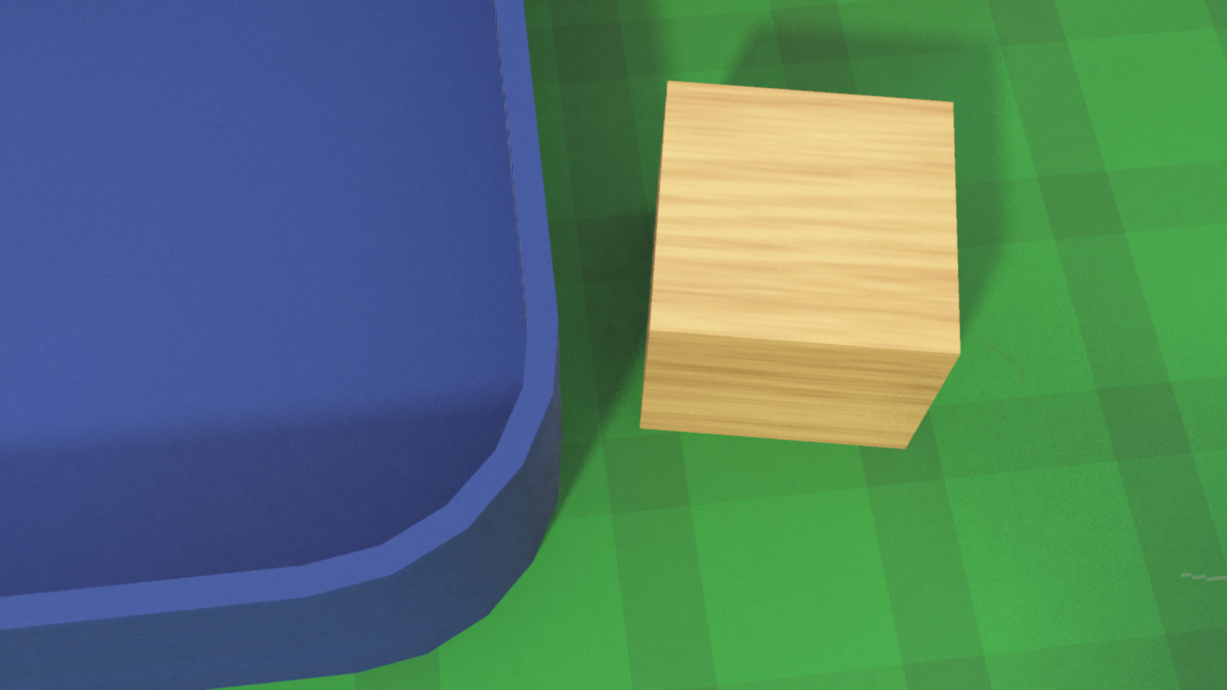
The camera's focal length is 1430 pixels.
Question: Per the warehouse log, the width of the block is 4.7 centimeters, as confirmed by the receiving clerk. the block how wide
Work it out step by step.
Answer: True span = 4.7 cm (from the question)
There's nothing to calculate: the width is 4.7 cm.
